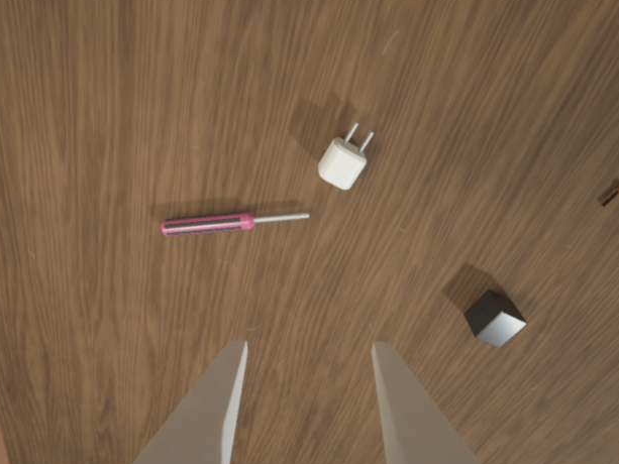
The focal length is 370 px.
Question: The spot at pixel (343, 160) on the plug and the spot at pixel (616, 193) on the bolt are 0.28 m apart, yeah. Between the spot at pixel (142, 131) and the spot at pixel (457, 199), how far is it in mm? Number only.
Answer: 317

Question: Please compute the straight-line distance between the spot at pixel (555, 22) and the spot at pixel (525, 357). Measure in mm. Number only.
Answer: 399

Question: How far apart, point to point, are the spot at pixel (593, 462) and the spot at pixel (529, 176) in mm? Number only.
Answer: 569

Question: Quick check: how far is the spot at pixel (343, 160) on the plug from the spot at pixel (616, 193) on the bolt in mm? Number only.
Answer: 280

